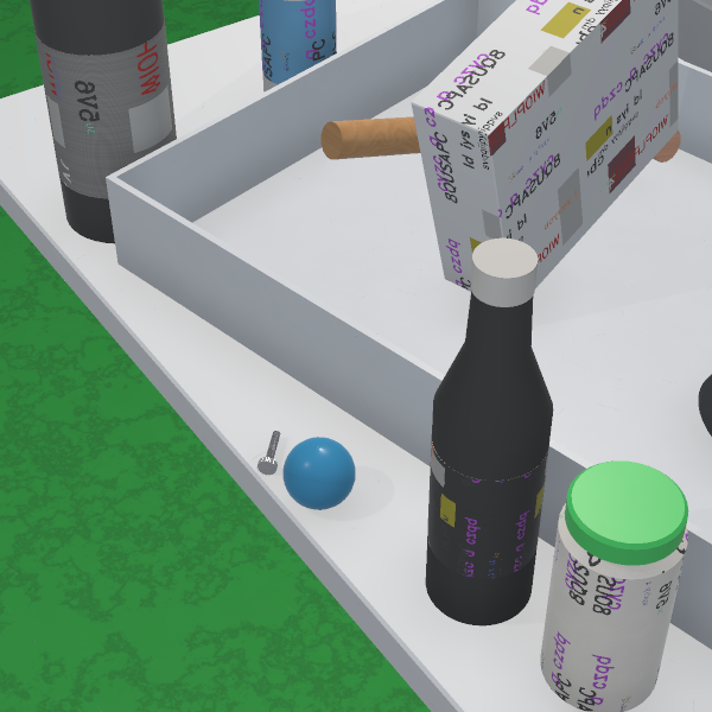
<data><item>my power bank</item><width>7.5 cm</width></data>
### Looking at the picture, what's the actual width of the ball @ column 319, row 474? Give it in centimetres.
Around 4.1 cm.

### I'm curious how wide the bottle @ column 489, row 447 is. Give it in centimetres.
Around 5.8 cm.

